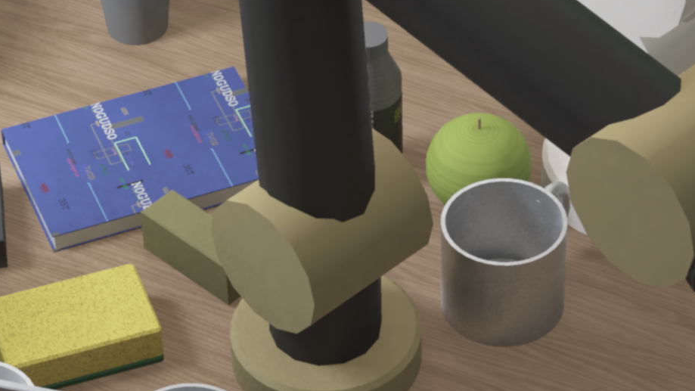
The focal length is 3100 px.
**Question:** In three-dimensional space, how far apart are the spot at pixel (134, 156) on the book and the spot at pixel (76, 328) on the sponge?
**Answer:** 0.21 m

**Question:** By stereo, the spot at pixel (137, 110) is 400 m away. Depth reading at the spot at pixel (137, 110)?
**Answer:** I think there's been a mix-up: it looks like 2.44 m, not 400 m.

